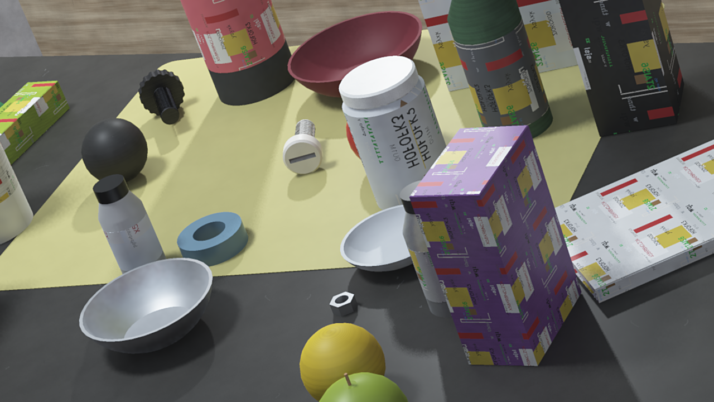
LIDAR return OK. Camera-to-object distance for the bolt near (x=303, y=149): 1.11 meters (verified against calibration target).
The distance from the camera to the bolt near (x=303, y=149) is 1.11 meters.
